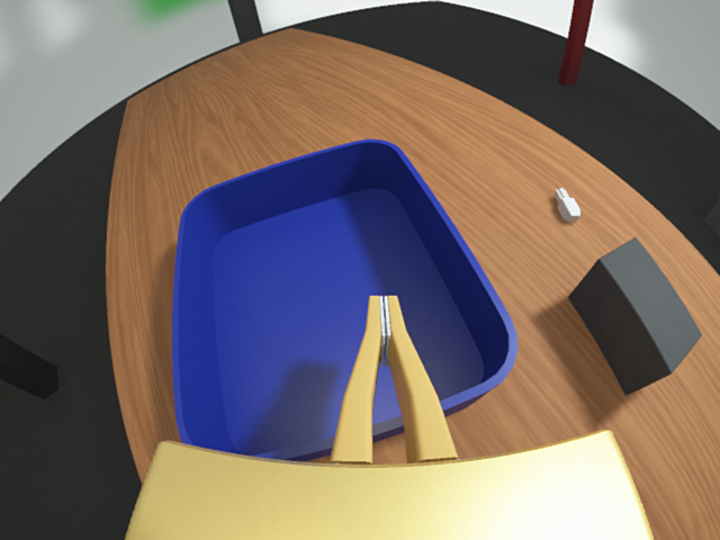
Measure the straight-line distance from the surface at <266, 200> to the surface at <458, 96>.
roughly 12.7in

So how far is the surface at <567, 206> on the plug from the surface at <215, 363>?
roughly 12.6in

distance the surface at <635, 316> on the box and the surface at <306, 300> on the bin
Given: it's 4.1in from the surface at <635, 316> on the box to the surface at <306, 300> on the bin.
4.1in

